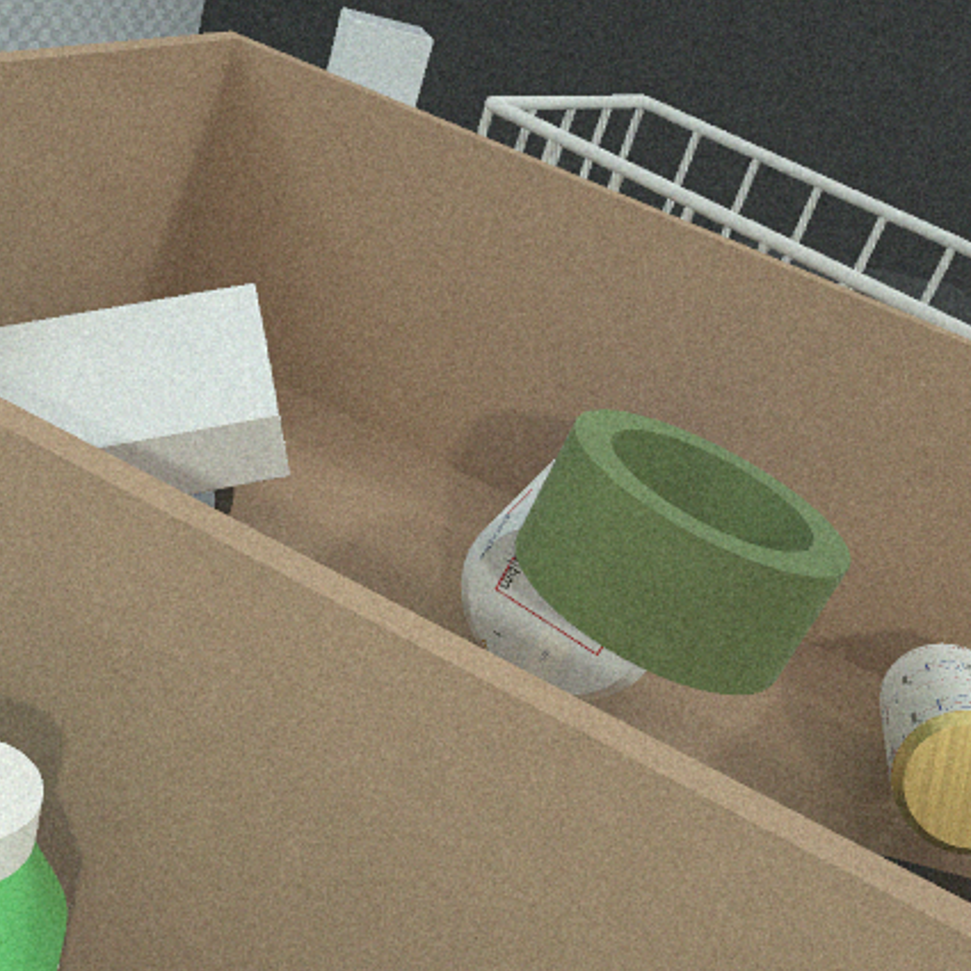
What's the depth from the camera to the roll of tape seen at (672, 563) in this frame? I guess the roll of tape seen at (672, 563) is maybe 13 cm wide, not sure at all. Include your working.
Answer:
Real span ≈ 9.8 cm
Edge pixels: (544, 485), (811, 626)
Span in the image = √((811 − 544)² + (626 − 485)²) = 302 px
Focal length ≈ 1280 px
Distance = focal length × real span ÷ span in the image = 1280 × 9.8 ÷ 302 = 41.5 cm
